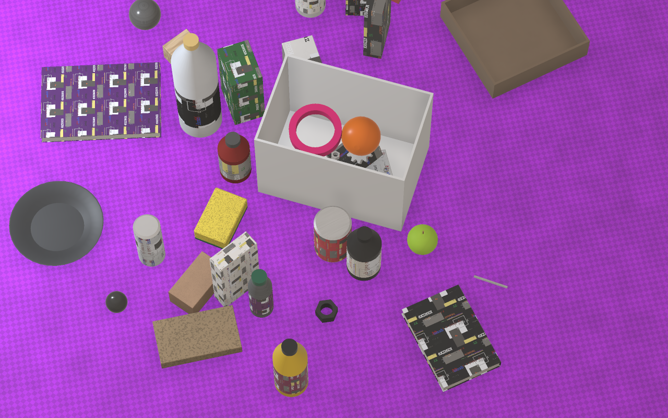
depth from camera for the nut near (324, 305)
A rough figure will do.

approx. 4 m

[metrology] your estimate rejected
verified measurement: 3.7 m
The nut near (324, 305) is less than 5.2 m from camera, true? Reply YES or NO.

YES

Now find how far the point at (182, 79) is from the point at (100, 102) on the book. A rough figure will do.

approx. 0.3 m

